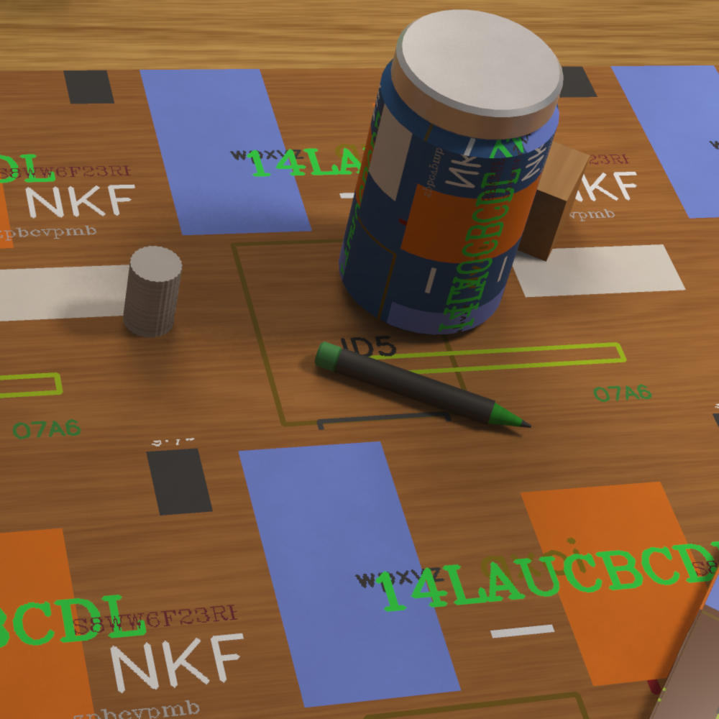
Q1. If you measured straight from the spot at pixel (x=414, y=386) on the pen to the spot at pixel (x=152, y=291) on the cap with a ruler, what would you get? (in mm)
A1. 113

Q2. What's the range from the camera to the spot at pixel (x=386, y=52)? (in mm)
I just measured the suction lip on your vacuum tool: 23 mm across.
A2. 2076

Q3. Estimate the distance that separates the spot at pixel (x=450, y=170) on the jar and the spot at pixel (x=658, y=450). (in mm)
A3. 150

